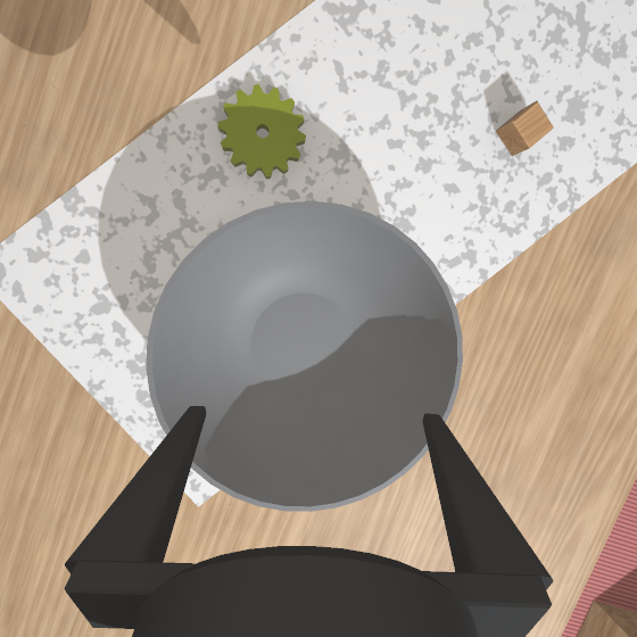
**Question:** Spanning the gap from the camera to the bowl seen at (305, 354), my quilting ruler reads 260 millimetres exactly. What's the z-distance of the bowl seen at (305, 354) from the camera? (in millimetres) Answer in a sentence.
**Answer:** In camera coordinates, the bowl seen at (305, 354) has a depth of 260 millimetres.

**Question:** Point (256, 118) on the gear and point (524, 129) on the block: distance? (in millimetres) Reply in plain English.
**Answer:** Straight-line distance, point (256, 118) on the gear to point (524, 129) on the block: 162 millimetres.

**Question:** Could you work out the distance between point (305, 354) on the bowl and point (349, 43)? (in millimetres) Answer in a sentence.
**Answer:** The 3D distance between point (305, 354) on the bowl and point (349, 43) comes to 193 millimetres.

